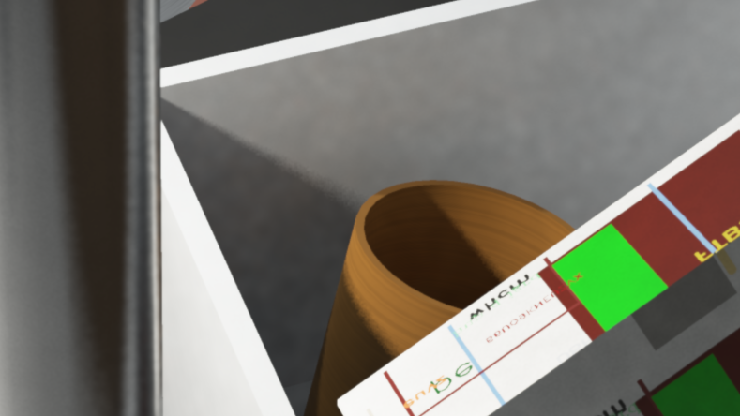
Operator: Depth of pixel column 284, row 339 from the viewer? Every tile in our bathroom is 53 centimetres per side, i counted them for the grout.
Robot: Pixel column 284, row 339 has a depth from the camera of 114.5 centimetres.
